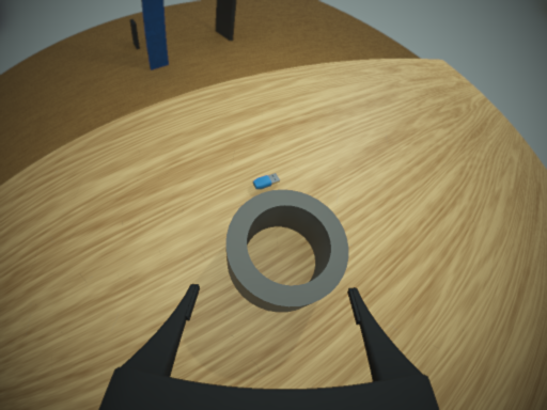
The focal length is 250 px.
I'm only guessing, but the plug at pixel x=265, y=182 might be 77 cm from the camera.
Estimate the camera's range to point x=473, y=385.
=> 19.1 cm
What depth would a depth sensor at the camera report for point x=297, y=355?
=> 20.7 cm
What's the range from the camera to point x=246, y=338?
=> 20.8 cm
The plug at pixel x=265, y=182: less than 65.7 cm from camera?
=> yep
